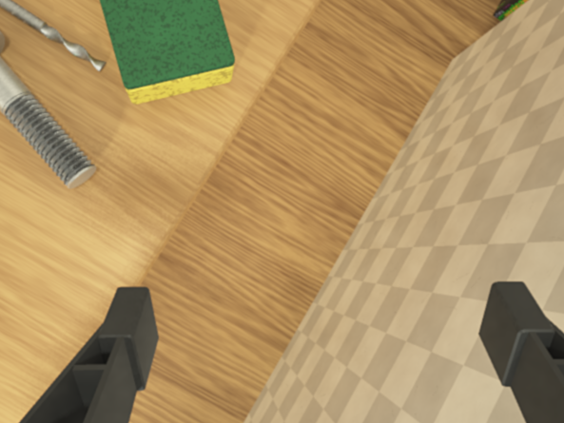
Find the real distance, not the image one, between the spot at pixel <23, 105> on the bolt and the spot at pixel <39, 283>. 101mm
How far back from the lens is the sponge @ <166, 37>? 283mm
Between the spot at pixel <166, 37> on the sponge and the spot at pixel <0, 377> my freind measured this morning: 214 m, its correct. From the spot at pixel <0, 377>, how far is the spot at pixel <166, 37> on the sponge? Roughly 214mm. The 214 m figure must have the wrong number or unit.
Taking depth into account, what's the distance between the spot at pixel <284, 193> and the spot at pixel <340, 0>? 420mm
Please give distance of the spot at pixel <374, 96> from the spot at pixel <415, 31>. 170mm
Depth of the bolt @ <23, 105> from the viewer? 273mm
